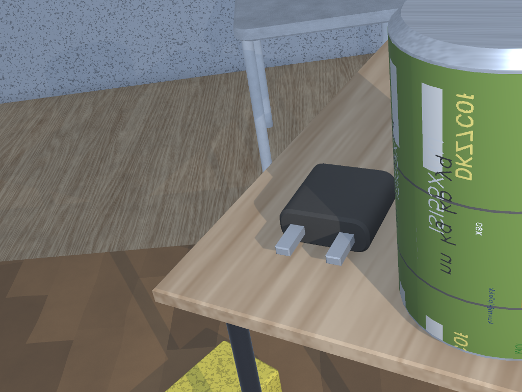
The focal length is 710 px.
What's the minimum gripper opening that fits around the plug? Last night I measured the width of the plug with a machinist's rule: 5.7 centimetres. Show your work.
Real span = 5.7 cm (from the question)
No estimate is needed, so the answer is 5.7 cm.
